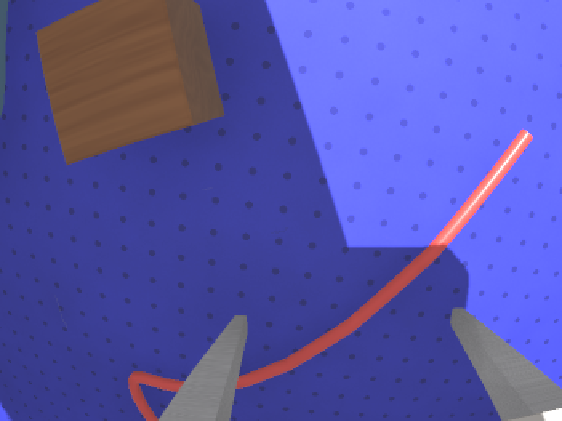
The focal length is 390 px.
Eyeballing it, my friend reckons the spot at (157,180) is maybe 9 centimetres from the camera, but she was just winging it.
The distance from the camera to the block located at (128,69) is 9 centimetres.
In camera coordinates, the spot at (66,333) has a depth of 16 centimetres.
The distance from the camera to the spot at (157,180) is 14 centimetres.
